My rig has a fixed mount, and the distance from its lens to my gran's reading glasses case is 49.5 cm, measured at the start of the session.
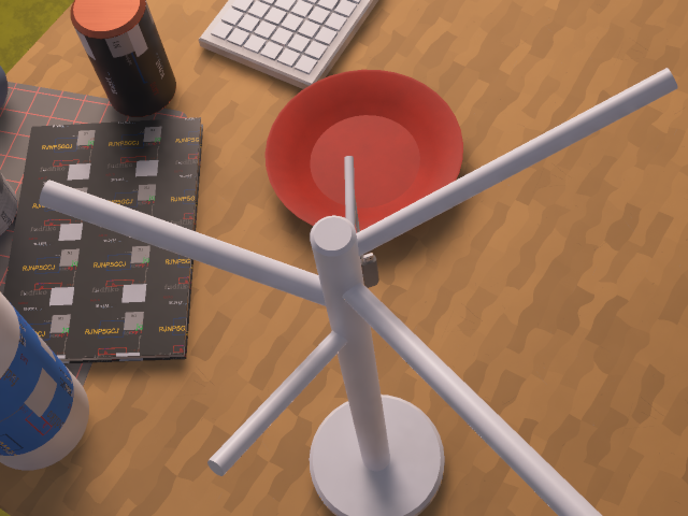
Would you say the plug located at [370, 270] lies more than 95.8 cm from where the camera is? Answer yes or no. No.
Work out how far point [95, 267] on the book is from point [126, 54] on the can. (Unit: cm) 18.6 cm.
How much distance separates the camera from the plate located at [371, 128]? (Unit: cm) 93.1 cm.
